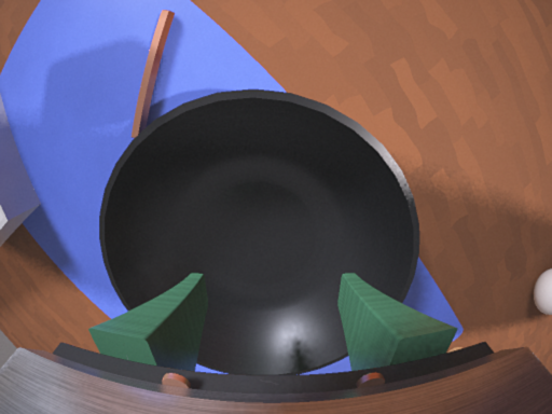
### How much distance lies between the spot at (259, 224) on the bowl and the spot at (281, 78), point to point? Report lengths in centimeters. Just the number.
7.5

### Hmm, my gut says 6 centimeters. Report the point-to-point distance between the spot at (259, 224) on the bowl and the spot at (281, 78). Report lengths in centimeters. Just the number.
7.5

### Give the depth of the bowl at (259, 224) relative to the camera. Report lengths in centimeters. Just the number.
13.8

